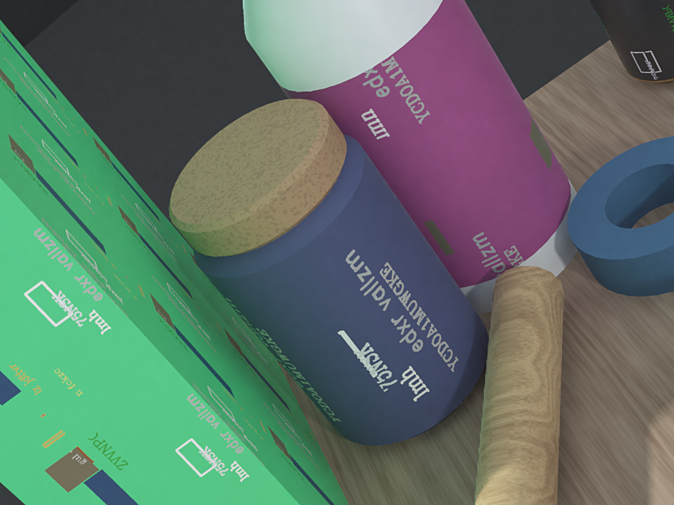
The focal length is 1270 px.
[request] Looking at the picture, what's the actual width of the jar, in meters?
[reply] Somewhere near 0.065 m.
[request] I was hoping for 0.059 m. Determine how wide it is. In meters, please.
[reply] My estimate is 0.065 m.
